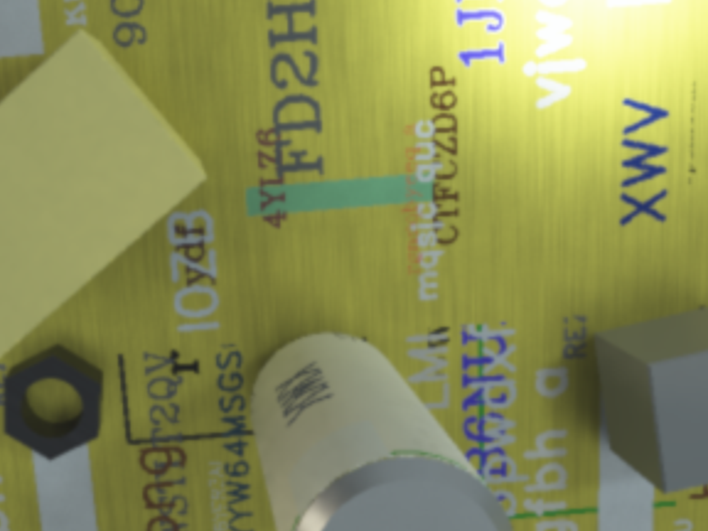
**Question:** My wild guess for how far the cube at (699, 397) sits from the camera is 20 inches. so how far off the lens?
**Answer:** roughly 13.5 inches

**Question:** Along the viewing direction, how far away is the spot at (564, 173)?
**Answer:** roughly 14.6 inches

